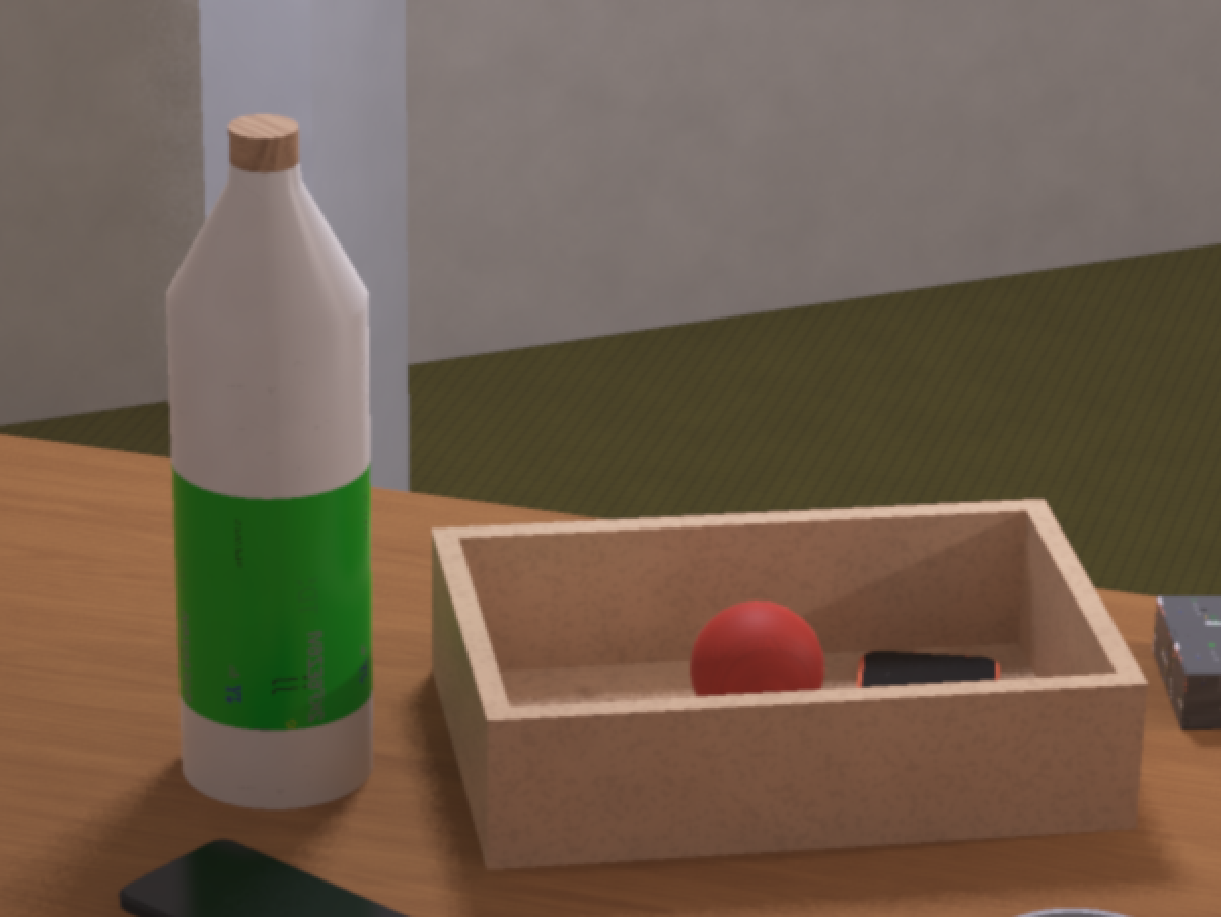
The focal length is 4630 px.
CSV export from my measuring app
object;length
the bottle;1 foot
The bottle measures 0.3 feet across.
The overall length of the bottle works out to 1 foot.
